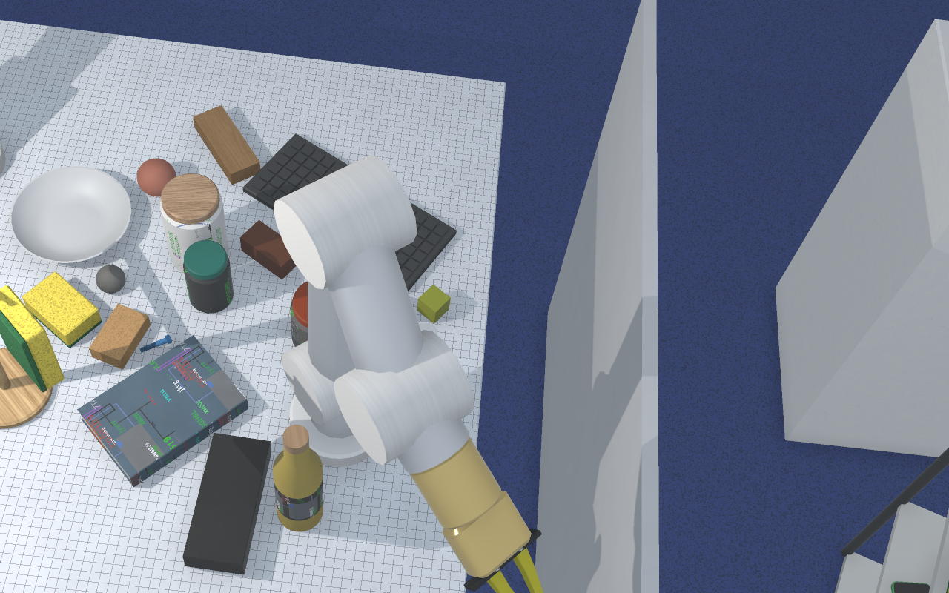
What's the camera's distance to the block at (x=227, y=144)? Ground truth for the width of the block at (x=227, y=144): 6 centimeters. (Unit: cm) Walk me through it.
Real size: about 6.0 cm (your figure)
Edge pixels: (211, 154), (241, 134)
Apparent size = sqrt((241 - 211)^2 + (154 - 134)^2) = 36 px
Focal length: about 1230 px
Depth = focal length * real size / apparent size = 1230 * 6.0 / 36 = 205.0 cm
